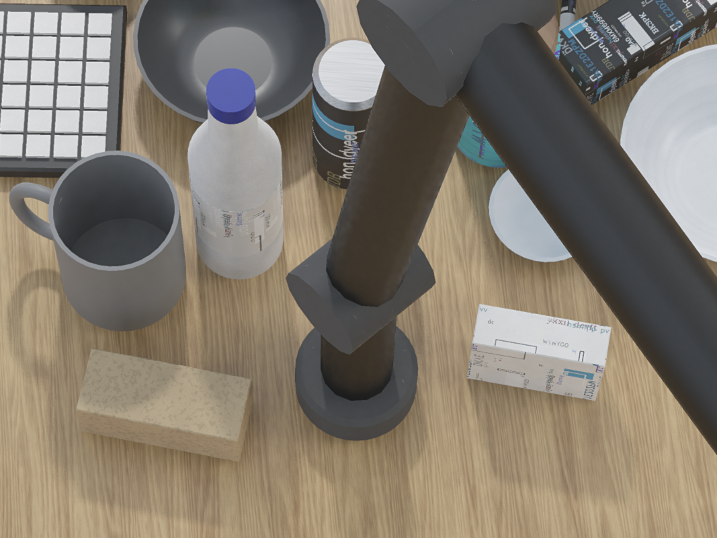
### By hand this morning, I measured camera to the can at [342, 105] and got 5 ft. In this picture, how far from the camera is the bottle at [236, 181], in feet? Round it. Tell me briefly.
Depth: 5 ft.

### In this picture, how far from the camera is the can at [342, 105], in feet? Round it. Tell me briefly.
5 ft.

